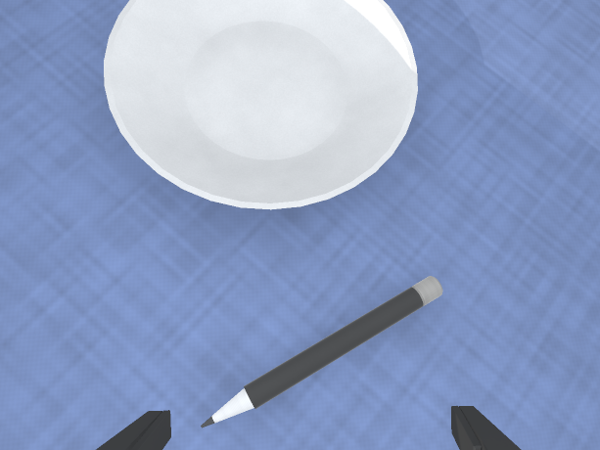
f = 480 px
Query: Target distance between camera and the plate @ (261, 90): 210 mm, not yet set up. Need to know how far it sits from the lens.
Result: 262 mm
